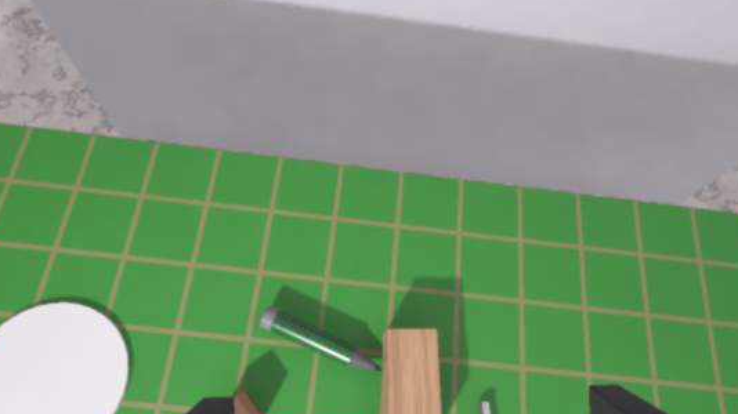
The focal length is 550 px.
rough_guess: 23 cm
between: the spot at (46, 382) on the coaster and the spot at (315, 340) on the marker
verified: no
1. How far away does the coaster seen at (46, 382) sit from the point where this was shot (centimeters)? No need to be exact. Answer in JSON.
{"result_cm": 36}
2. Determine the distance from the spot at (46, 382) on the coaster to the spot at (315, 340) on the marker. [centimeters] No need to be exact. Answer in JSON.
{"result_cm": 18}
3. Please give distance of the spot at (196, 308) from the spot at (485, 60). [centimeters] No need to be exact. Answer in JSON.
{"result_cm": 60}
